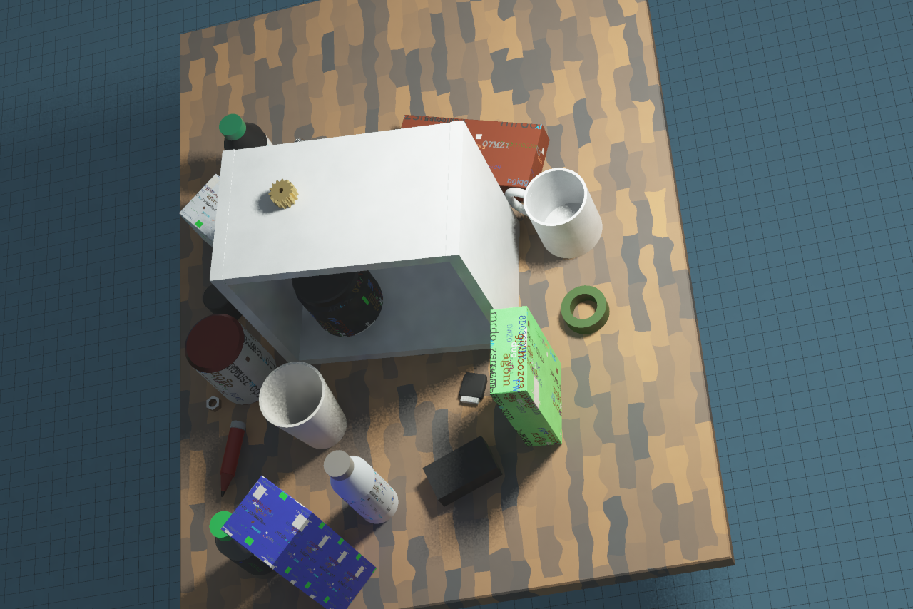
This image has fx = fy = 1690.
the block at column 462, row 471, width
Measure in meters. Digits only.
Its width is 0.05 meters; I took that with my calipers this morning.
0.05

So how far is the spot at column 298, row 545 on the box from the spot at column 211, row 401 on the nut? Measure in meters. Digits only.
0.37

